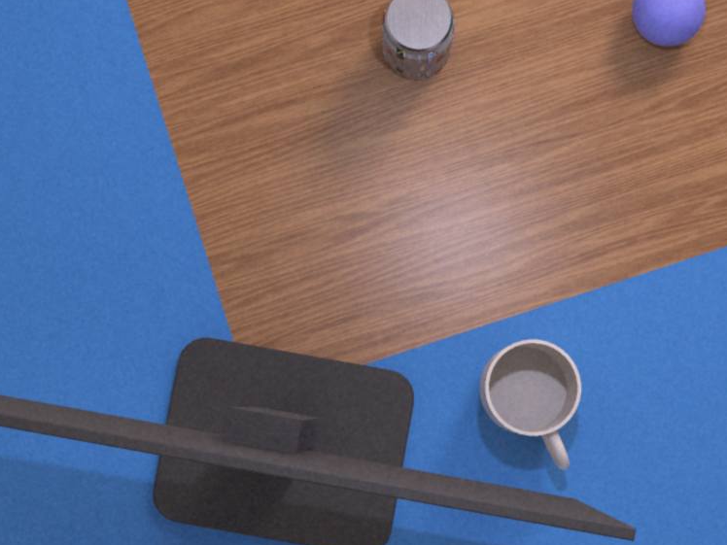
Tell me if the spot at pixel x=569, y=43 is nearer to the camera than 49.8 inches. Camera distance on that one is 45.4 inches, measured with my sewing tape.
Yes
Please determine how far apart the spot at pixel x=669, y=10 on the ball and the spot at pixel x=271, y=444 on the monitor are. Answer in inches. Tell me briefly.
Straight line: 18.1 inches.
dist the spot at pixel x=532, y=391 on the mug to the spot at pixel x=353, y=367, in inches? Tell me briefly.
I get 5.4 inches.
